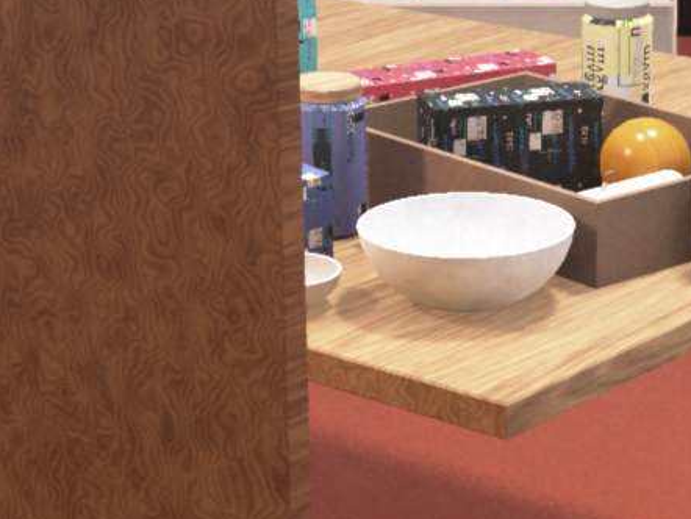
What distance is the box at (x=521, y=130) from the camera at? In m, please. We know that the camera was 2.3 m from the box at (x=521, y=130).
2.3

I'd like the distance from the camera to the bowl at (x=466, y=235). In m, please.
2.14

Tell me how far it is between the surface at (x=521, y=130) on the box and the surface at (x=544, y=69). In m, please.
0.25

